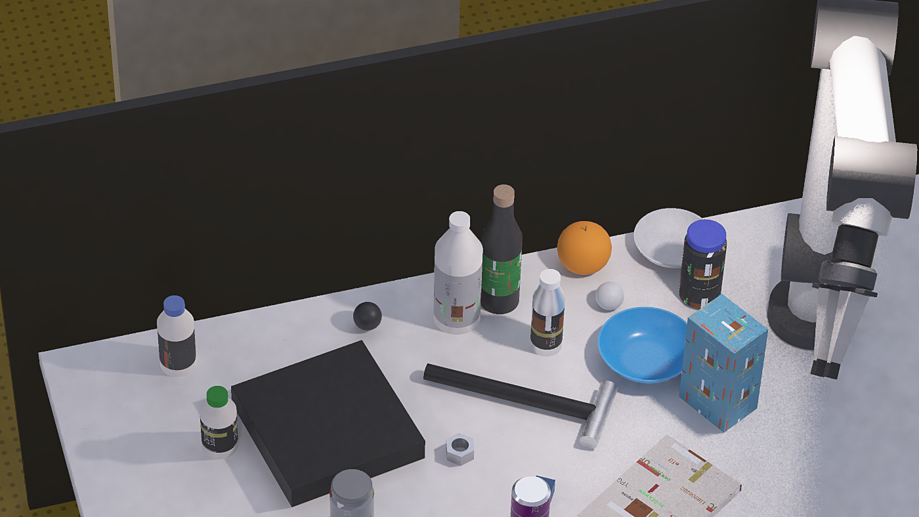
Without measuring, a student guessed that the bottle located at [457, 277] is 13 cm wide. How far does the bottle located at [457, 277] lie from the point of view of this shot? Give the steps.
Physical size ~ 6.8 cm
Endpoints: (434, 272), (481, 273)
Apparent size = sqrt((481 - 434)**2 + (273 - 272)**2) = 47 px
Focal length ~ 3090 px
Depth = focal length * physical size / apparent size = 3090 * 6.8 / 47 = 447.1 cm
